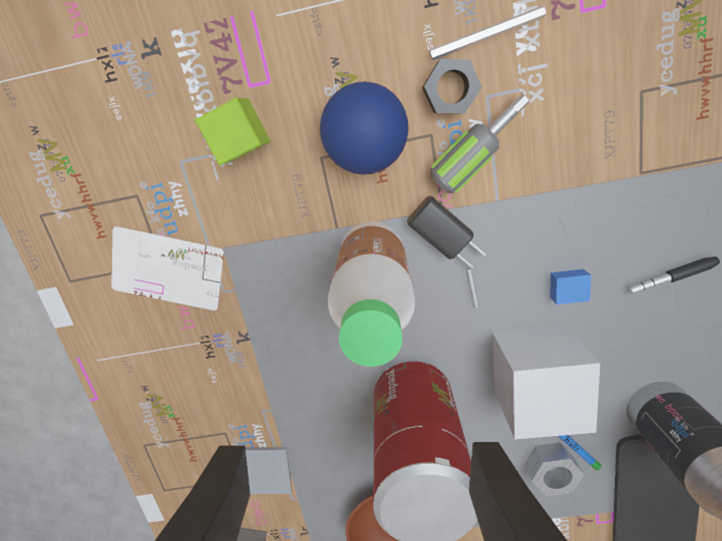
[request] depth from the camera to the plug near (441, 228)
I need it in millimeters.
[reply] 312 mm.
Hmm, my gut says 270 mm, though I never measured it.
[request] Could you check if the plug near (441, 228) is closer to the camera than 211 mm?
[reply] No.
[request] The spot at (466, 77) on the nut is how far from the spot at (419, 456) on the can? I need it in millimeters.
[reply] 238 mm.
